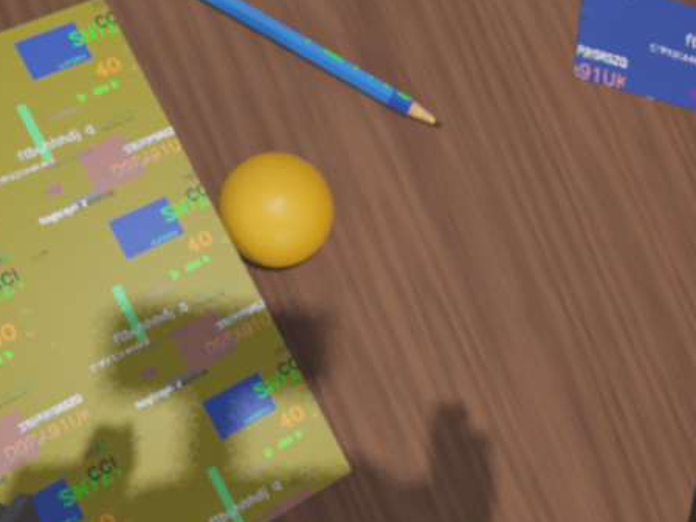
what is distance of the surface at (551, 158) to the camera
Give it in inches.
It's 11.4in away.
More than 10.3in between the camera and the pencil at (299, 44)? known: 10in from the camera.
no
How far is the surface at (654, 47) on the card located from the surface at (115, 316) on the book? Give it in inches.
I get 10.4in.
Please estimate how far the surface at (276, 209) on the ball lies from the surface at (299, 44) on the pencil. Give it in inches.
I get 3.3in.
